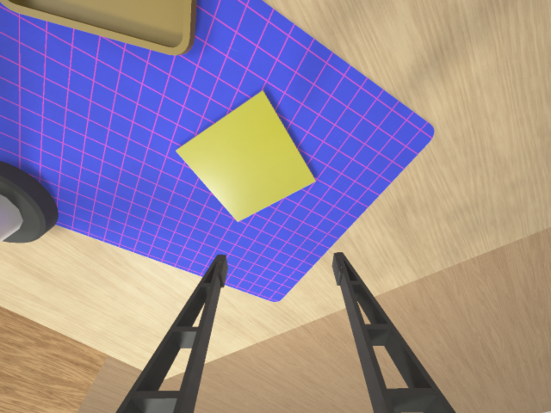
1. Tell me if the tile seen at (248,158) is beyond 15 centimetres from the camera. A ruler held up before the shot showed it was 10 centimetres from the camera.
No.
